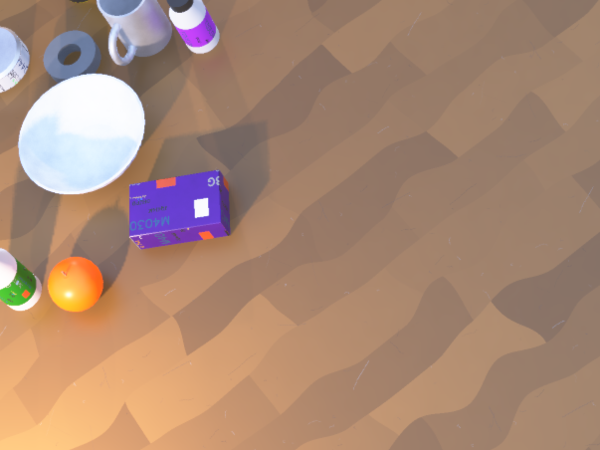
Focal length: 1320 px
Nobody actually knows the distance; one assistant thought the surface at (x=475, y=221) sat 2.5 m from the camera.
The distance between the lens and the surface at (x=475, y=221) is 1.47 m.
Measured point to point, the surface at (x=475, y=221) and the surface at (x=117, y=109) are 0.47 m apart.
